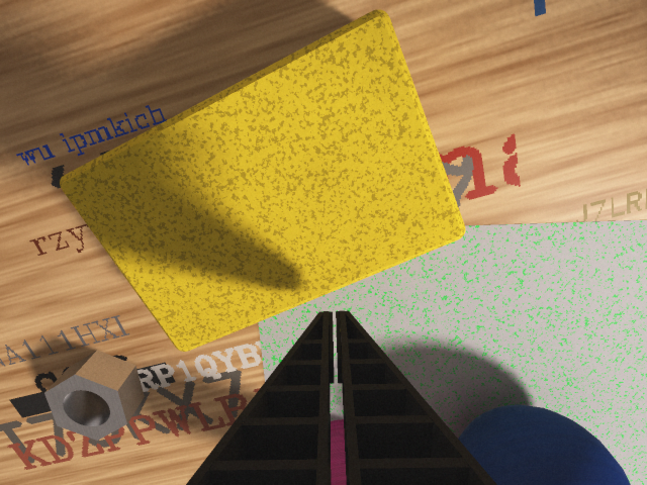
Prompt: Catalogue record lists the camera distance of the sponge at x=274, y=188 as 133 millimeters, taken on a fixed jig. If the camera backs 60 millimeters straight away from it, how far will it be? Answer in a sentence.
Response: That comes to 193 millimeters.

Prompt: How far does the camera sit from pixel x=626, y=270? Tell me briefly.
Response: Depth: 184 millimeters.

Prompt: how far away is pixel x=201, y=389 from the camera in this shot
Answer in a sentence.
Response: That's 213 millimeters.

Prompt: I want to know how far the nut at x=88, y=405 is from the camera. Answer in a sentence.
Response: The camera is 208 millimeters from the nut at x=88, y=405.

